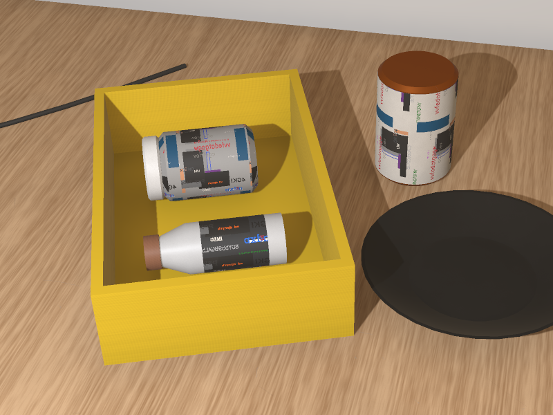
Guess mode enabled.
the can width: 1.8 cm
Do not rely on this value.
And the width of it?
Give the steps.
Depth ≈ 94.4 cm
Opposite edges: (376, 116), (454, 120)
Span in pixels = sqrt((454 - 376)^2 + (120 - 116)^2) = 78 px
Focal length ≈ 1020 px
Real span = depth * span in pixels / focal length = 94.4 * 78 / 1020 = 7.2 cm
